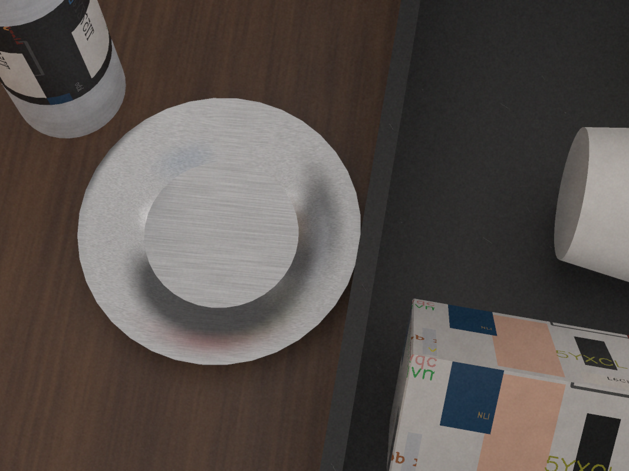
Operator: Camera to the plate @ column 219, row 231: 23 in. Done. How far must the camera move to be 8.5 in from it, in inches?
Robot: 14.5 in
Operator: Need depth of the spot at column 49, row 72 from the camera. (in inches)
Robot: about 20.9 in
